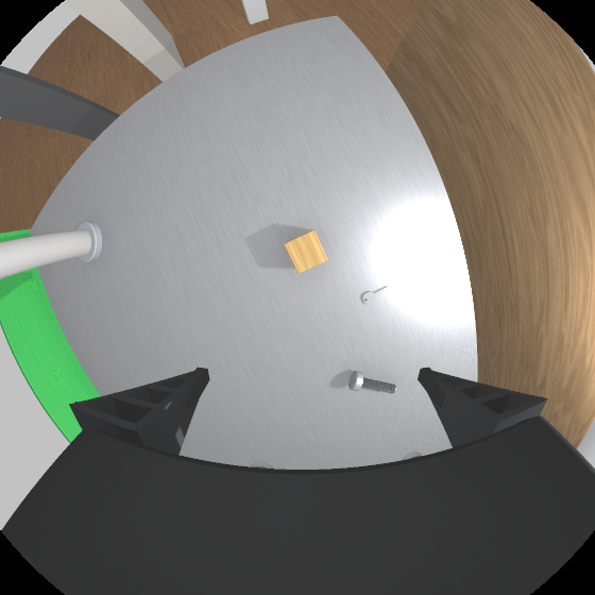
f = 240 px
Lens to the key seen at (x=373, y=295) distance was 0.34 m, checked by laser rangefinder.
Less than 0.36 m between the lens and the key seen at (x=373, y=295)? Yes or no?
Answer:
yes
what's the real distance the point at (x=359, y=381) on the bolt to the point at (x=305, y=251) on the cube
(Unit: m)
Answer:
0.221
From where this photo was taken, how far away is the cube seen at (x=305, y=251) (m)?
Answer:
0.287
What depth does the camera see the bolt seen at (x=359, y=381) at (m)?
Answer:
0.351
